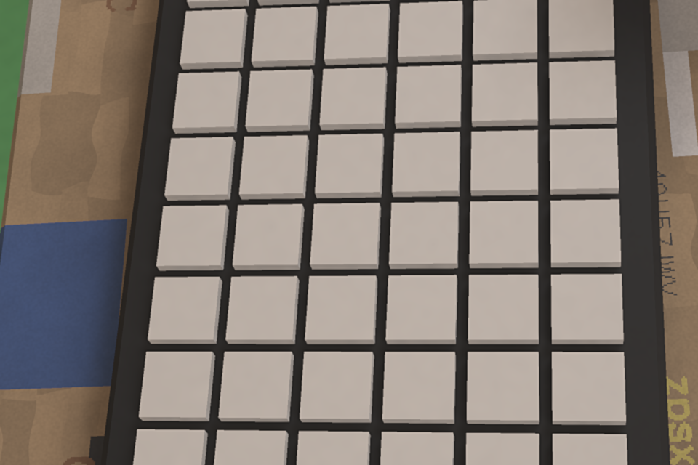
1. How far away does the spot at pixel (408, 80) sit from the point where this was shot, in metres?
0.346
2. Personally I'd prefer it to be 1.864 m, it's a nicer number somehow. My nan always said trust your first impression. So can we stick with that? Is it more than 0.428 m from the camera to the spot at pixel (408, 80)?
no
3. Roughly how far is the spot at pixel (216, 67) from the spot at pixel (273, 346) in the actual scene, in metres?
0.079
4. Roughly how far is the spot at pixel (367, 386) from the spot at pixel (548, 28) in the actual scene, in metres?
0.105
